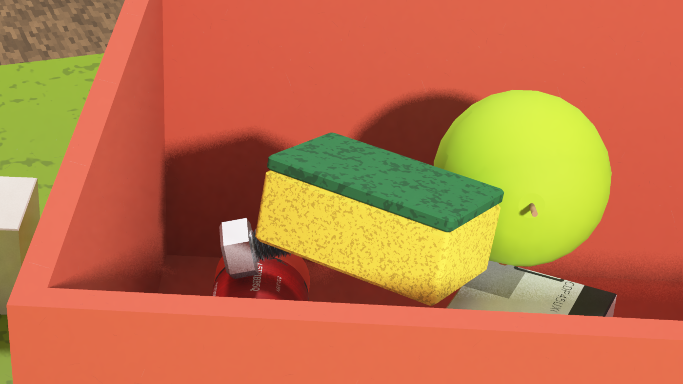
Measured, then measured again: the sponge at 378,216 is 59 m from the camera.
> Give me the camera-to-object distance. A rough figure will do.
That 59 m doesn't fit this picture. I'd estimate 59 centimetres.
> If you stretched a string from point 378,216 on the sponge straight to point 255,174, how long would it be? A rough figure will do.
19 centimetres
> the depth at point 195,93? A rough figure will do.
74 centimetres
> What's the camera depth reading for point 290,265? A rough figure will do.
71 centimetres
